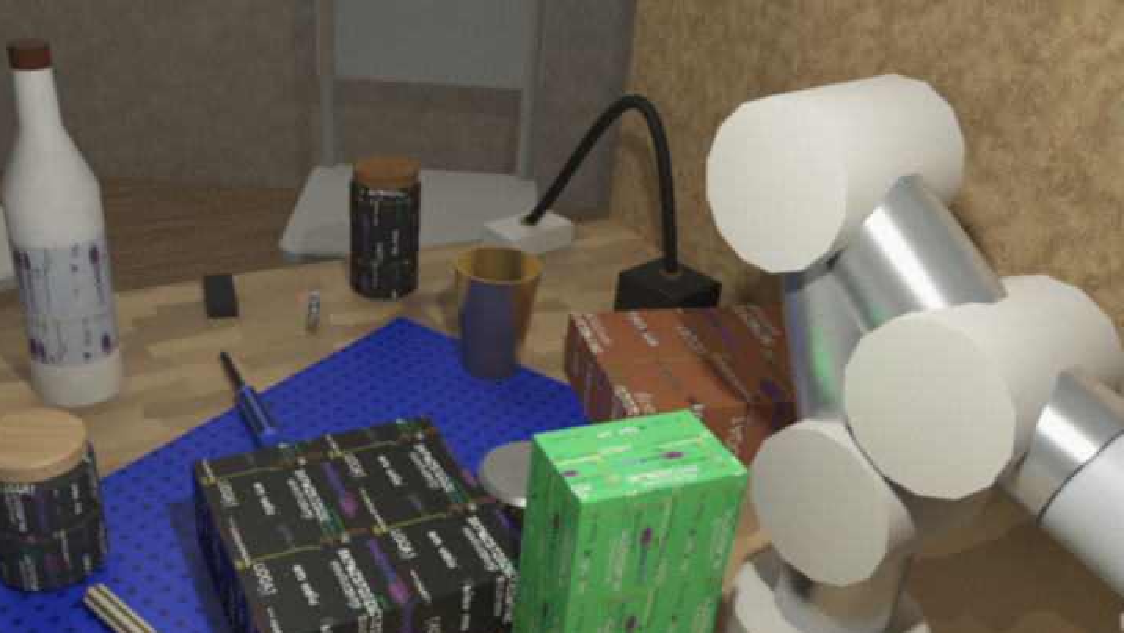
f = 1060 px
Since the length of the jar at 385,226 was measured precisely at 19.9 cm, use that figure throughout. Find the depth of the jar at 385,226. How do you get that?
Actual size = 19.9 cm (given)
Edge pixels: (385, 154), (385, 300)
Apparent size = 300 - 154 = 146 px
Distance from the camera = focal length * actual size / apparent size = 1060 * 19.9 / 146 = 144.5 cm
